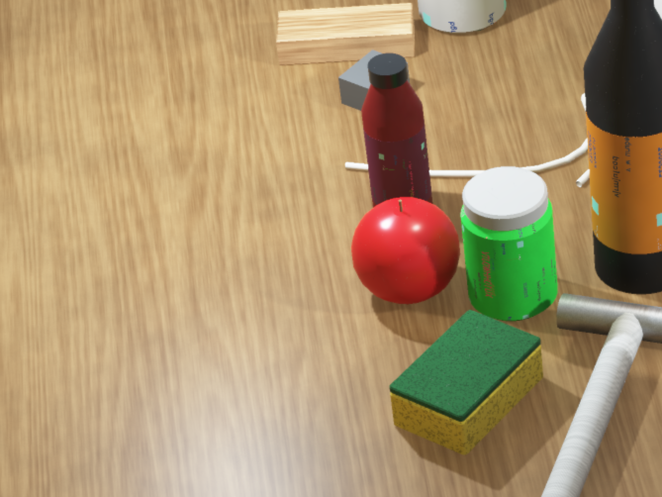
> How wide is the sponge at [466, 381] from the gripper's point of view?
0.08 m
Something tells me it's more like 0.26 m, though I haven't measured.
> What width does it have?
0.08 m
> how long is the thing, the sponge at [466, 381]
0.11 m
